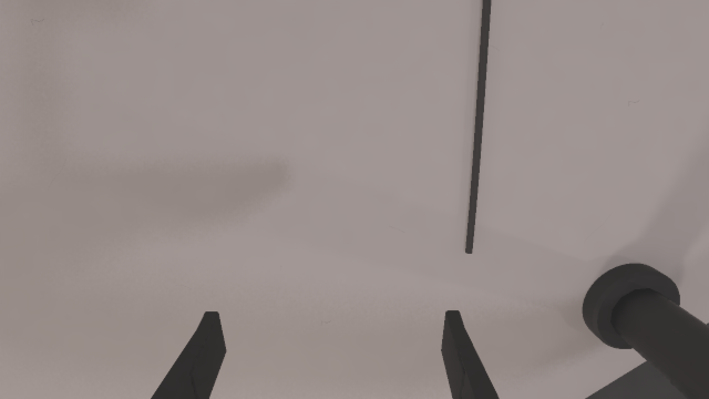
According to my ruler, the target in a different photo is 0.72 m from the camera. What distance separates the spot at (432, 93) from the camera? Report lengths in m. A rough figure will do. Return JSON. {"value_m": 0.35}
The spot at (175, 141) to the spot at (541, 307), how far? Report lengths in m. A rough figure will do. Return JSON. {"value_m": 0.39}
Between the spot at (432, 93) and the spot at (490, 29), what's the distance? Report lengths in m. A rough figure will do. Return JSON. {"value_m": 0.07}
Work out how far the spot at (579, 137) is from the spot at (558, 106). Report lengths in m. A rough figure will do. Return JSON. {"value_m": 0.04}
